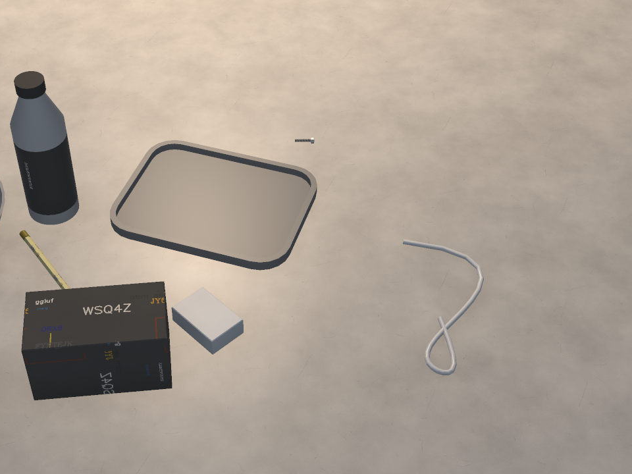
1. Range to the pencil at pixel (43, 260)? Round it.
Around 110 cm.
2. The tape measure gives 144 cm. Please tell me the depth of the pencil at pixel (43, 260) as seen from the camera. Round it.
144 cm.
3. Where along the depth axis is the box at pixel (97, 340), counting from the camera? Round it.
Around 123 cm.
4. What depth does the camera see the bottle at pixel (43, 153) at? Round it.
Around 141 cm.
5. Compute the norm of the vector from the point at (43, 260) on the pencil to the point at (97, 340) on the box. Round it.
Around 26 cm.
